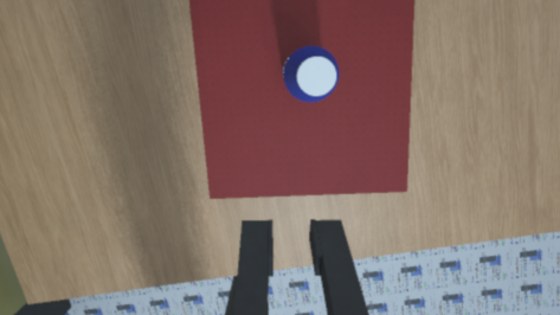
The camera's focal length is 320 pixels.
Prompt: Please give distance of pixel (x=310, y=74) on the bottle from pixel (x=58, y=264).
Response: Around 19 inches, point to point.

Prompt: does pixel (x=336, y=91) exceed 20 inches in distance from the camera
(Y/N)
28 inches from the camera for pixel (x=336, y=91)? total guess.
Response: N

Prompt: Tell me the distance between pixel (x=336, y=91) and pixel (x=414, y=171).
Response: 6 inches or so.

